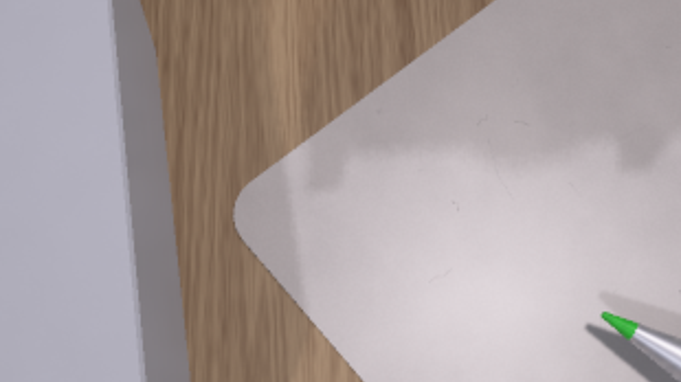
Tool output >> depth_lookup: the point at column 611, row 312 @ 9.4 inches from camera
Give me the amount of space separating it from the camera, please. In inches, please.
9.4 inches

